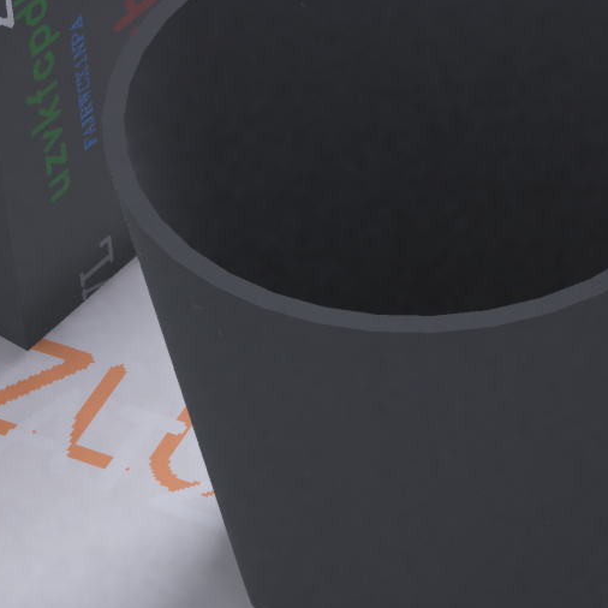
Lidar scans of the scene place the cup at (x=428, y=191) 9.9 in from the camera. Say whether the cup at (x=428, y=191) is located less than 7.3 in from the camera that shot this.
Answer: no
